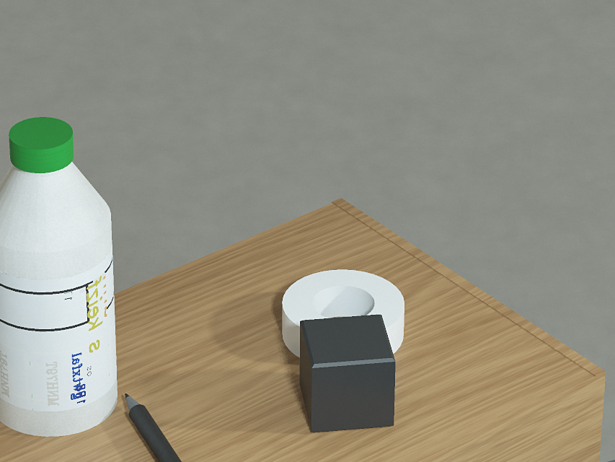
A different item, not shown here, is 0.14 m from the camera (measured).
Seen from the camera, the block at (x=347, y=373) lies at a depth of 1.4 m.
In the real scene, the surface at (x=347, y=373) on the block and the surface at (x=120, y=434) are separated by 0.1 m, point to point.
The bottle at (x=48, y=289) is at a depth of 1.4 m.
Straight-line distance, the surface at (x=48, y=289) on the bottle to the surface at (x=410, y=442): 0.2 m.
